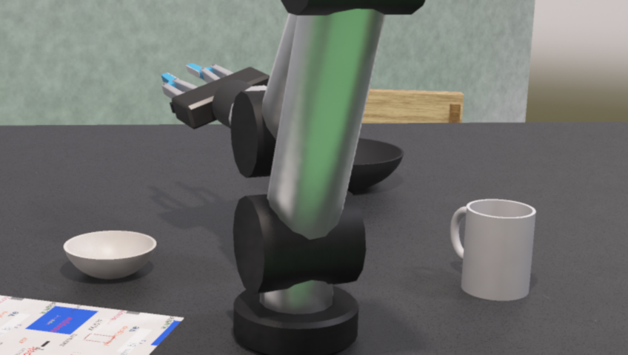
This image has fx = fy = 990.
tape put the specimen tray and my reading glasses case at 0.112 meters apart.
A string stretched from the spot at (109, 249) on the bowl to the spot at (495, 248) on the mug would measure 0.43 meters.
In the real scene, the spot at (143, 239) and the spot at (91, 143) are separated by 0.641 meters, point to point.
